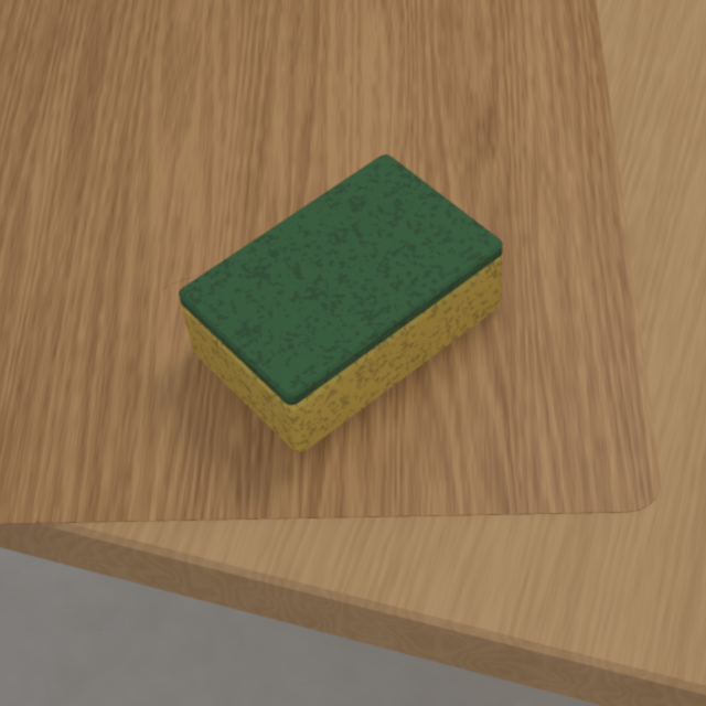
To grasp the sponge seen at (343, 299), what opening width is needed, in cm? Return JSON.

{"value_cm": 6.8}

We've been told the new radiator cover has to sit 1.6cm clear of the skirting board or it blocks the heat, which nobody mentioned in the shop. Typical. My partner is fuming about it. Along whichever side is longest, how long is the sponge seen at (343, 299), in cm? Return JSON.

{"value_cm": 10}

